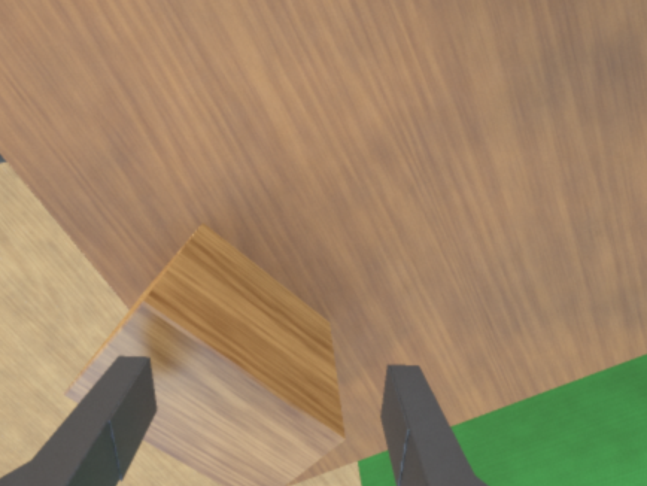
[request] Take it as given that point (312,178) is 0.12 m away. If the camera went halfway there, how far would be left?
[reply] 0.06 m
